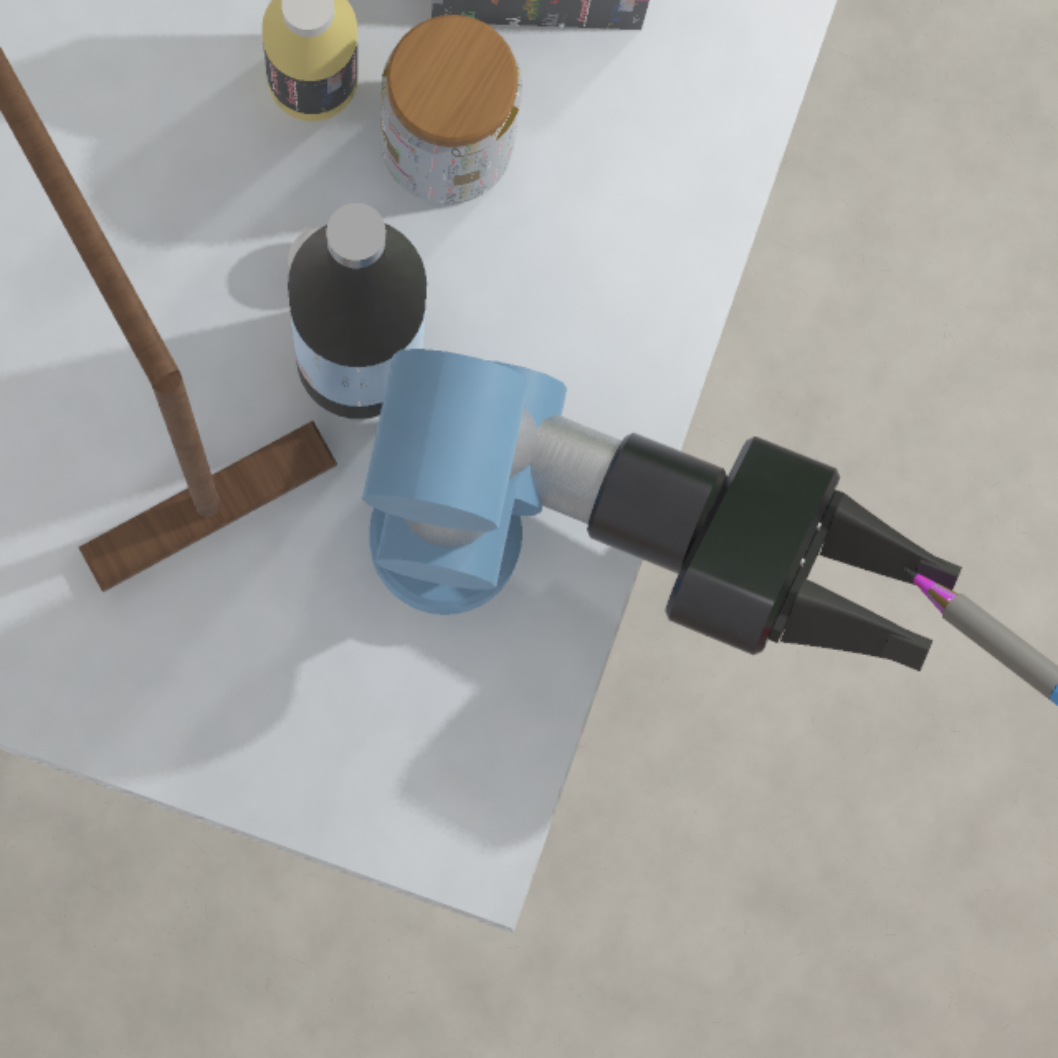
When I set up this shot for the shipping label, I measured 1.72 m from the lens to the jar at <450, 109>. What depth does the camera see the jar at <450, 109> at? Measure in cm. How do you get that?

Depth = 172.0 cm (from the question)
Answer: 172.0 cm
